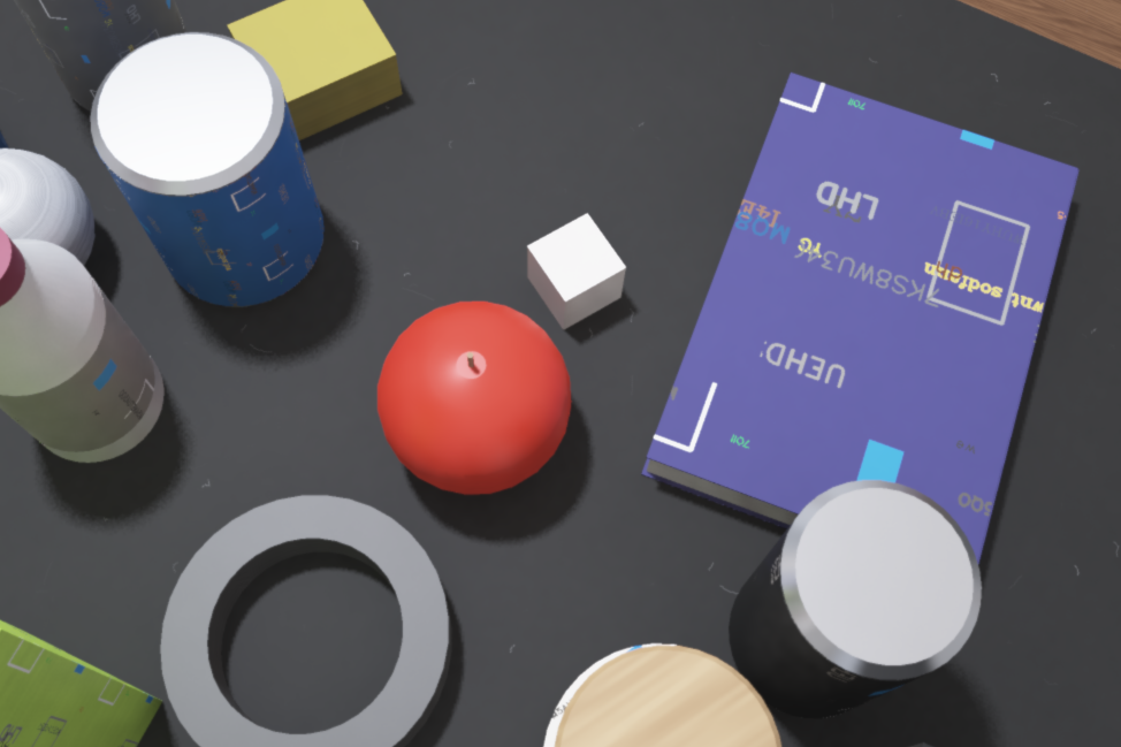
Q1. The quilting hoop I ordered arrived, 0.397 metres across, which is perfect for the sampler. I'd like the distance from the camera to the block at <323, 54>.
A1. 0.58 metres

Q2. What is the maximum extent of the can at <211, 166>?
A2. 0.124 metres

